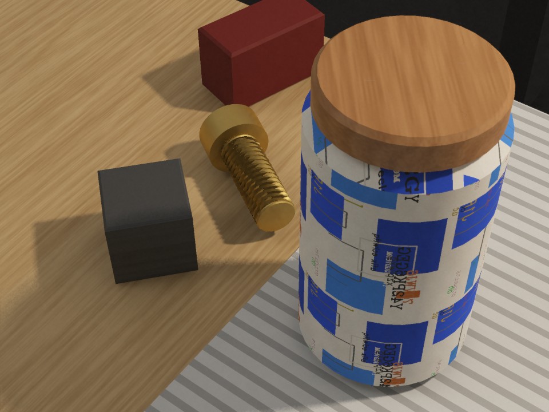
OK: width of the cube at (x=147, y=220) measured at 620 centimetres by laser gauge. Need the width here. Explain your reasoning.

620 centimetres can't be right, so I'll go by the picture.
Depth ≈ 40.0 cm
Endpoints: (104, 227), (191, 214)
Apparent size = √((191 - 104)² + (227 - 214)²) = 88 px
Focal length ≈ 940 px
Physical size = depth · apparent size / focal length = 40.0 · 88 / 940 = 3.7 cm
